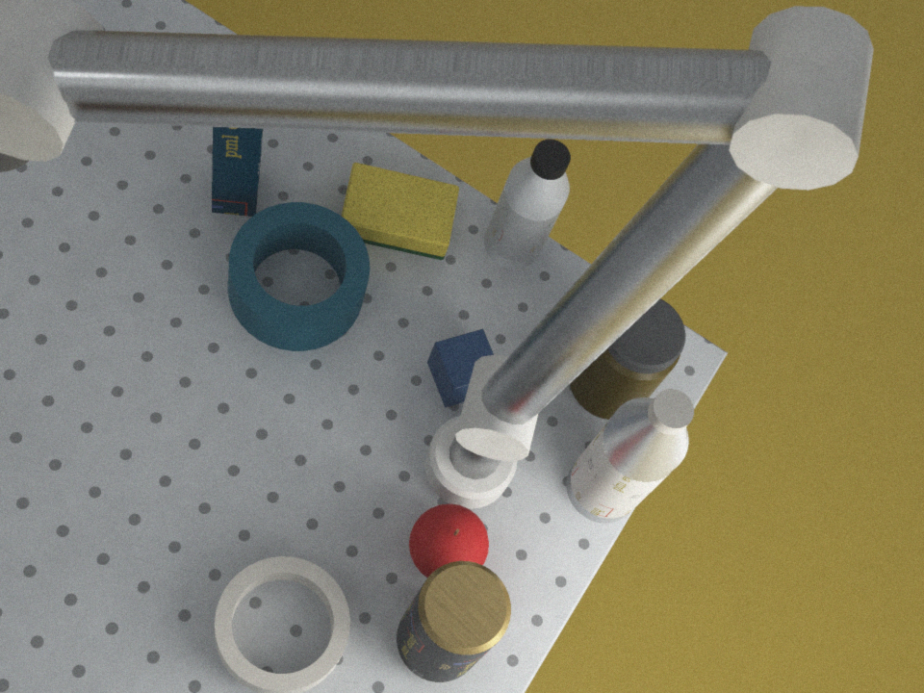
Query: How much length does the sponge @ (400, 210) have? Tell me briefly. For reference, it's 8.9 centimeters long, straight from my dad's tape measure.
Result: 8.9 centimeters.
